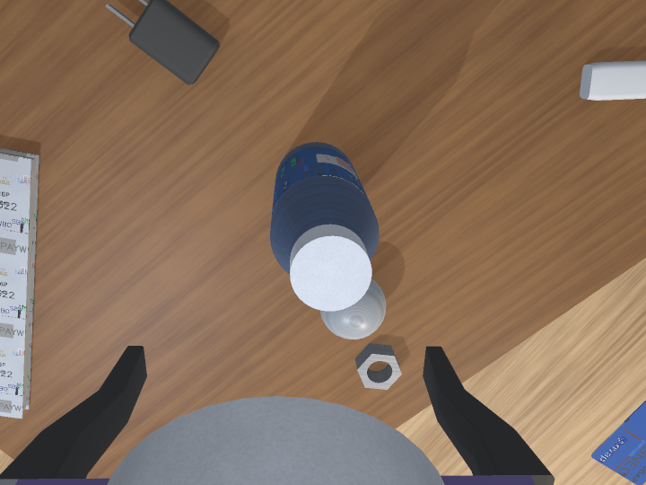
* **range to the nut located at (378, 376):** 37 centimeters
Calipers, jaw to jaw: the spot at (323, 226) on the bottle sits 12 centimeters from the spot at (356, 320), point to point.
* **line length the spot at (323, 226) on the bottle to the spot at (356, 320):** 12 centimeters
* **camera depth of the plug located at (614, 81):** 30 centimeters
